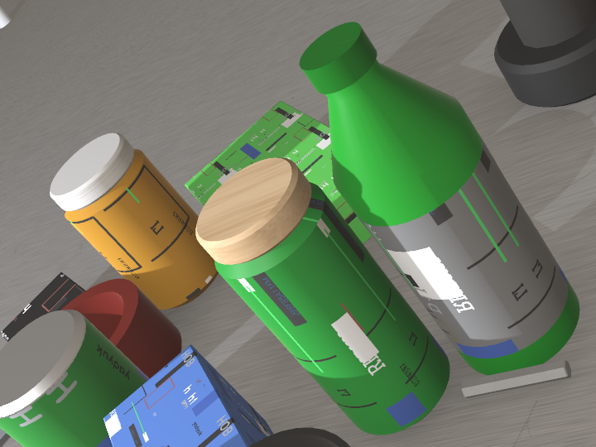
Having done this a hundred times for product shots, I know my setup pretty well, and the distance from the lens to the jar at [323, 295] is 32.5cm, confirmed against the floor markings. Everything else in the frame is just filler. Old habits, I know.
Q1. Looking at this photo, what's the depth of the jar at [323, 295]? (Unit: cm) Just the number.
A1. 32.5

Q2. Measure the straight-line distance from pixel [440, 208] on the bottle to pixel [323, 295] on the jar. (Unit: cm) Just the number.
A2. 5

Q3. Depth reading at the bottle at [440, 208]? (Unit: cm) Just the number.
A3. 31.1

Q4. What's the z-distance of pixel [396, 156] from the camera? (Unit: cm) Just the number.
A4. 30.4

